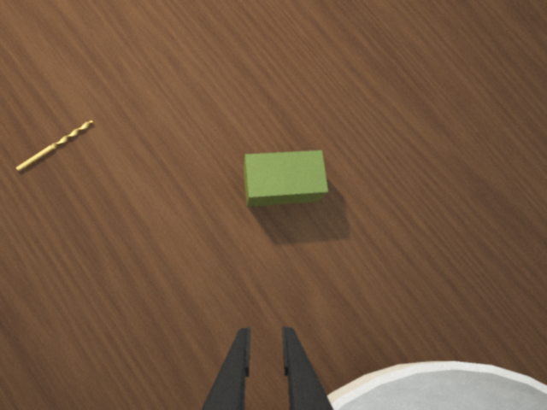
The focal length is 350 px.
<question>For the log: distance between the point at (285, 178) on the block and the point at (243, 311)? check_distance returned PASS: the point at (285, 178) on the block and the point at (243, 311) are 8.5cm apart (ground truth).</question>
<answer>8.5cm</answer>
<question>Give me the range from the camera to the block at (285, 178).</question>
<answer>21cm</answer>
